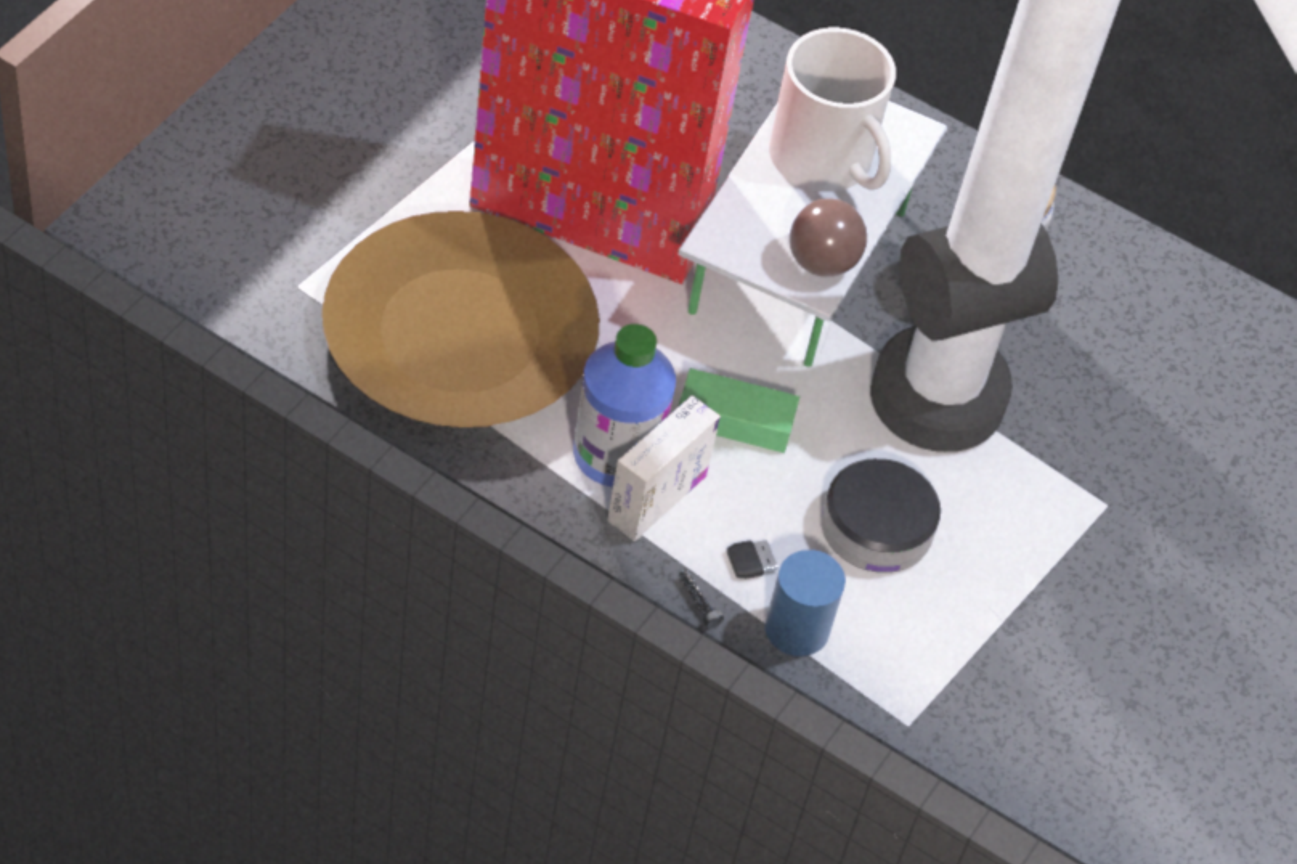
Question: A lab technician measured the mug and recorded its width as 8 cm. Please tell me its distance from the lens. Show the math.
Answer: True size = 8.0 cm, as given
Endpoints: (777, 108), (884, 112)
Size in the image = √((884 − 777)² + (112 − 108)²) = 107 px
Focal length ≈ 2700 px
Distance from the camera = focal length × true size / size in the image = 2700 × 8.0 / 107 = 201.9 cm
